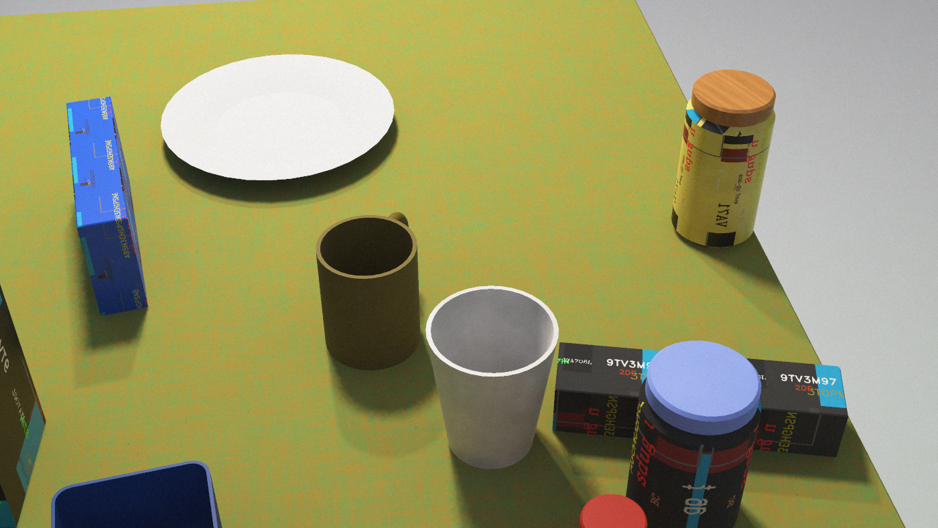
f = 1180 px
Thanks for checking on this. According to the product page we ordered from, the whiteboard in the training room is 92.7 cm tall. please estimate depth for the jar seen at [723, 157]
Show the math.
Real size: about 6.6 cm
Edge pixels: (680, 152), (766, 165)
Apparent size = sqrt((766 - 680)^2 + (165 - 152)^2) = 87 px
Distance from the camera = focal length * real size / apparent size = 1180 * 6.6 / 87 = 89.5 cm
